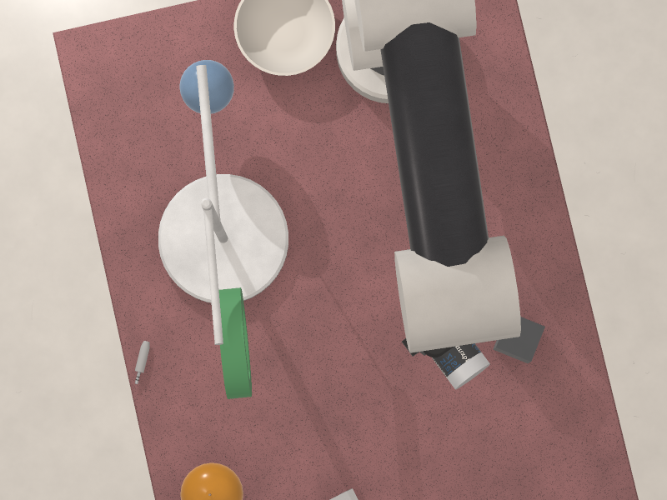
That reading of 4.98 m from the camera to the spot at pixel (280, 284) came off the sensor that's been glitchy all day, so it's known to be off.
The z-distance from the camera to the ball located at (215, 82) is 2.23 m.
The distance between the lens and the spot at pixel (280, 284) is 2.32 m.
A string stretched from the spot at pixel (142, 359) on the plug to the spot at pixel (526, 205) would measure 0.47 m.
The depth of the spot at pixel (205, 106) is 2.16 m.
